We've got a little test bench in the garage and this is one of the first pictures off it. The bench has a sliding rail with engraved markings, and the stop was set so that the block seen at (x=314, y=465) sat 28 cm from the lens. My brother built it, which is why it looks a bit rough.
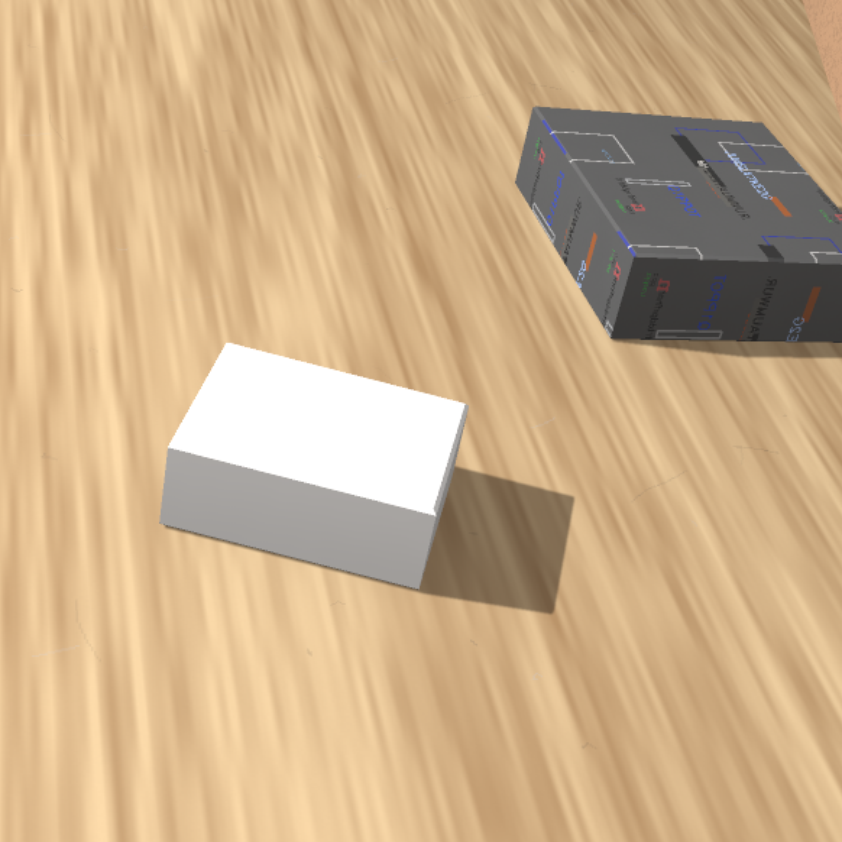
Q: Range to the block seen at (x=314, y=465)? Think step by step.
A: Depth ≈ 28.0 cm (from the question)
There's nothing to calculate: the depth is 28.0 cm.
